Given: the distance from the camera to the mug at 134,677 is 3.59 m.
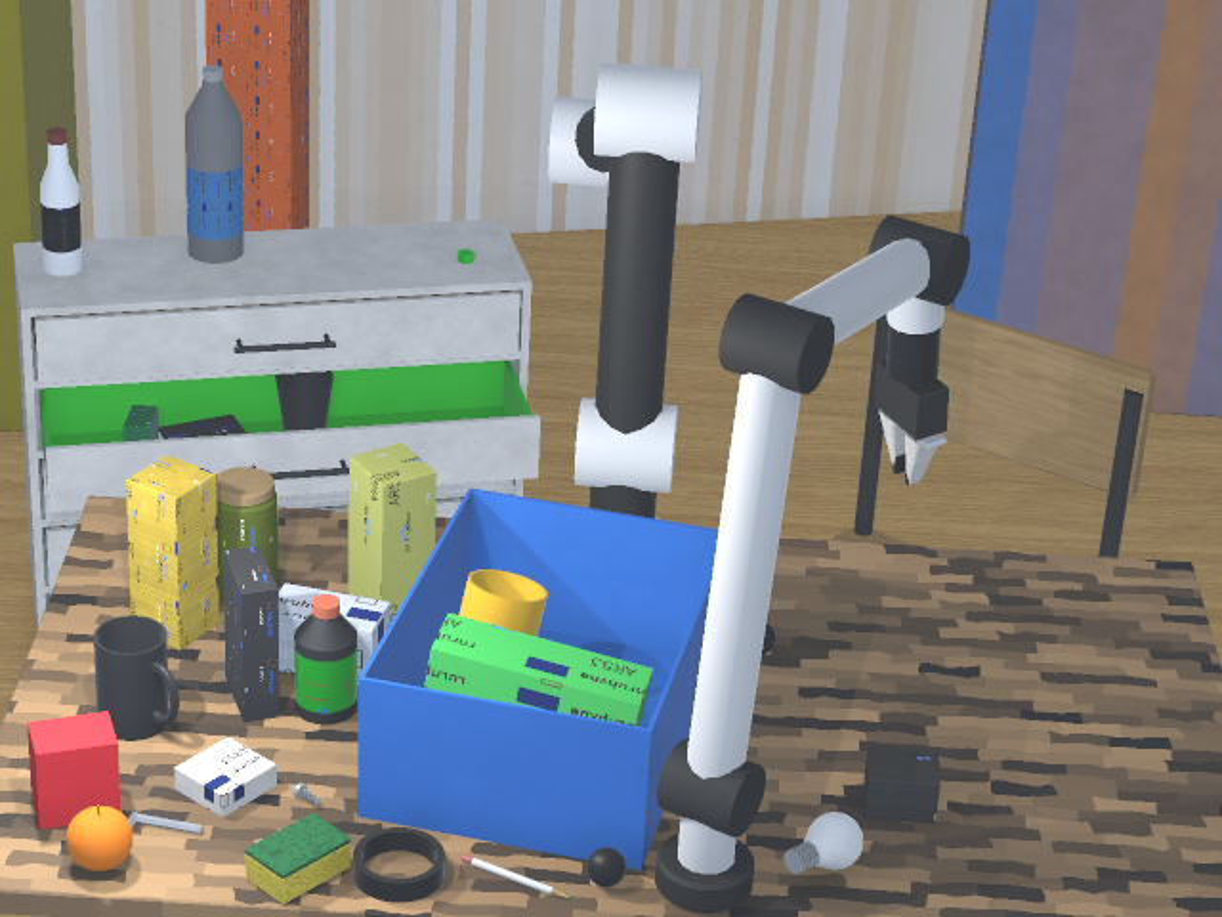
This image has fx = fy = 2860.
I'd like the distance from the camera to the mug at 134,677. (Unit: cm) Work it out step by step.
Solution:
Depth ≈ 359.0 cm (from the question)
No estimate is needed, so the answer is 359.0 cm.
